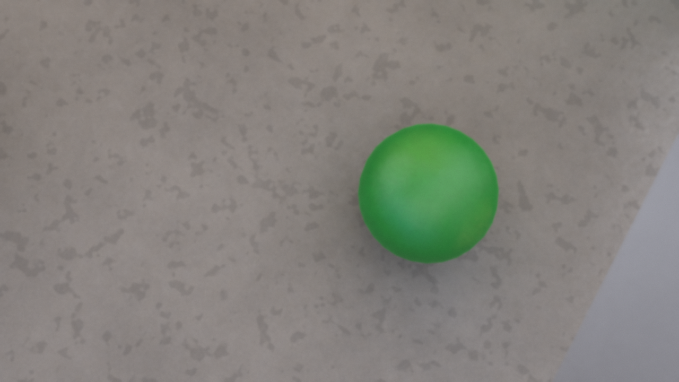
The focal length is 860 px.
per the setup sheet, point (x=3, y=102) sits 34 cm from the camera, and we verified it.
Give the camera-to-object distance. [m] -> The depth is 0.34 m.
